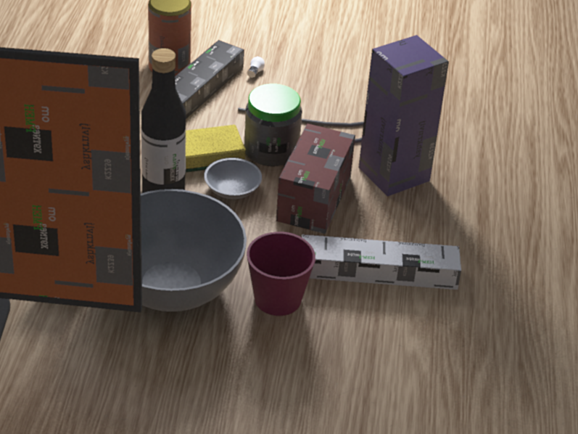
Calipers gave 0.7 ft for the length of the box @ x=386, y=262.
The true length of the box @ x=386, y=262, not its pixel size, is 0.7 ft.
